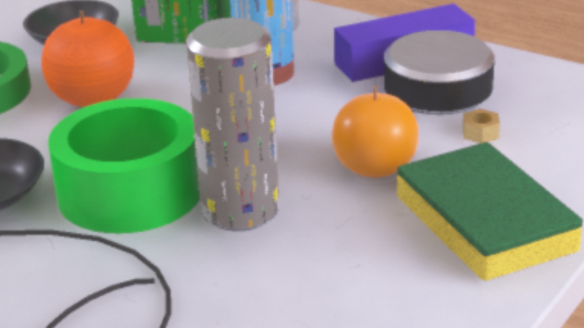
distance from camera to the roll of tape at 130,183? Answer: I'd estimate 806 mm.
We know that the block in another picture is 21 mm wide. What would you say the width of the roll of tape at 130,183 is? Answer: Around 96 mm across.
